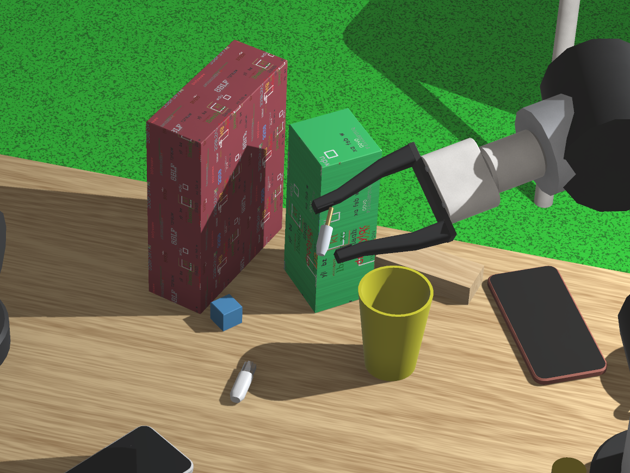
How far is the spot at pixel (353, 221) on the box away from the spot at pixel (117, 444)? roughly 0.32m
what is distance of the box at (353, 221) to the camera roughly 2.31m
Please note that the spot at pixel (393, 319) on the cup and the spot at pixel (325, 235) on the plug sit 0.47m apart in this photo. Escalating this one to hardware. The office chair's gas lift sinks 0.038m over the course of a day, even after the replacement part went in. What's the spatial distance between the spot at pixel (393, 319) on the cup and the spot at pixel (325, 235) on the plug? 0.47m
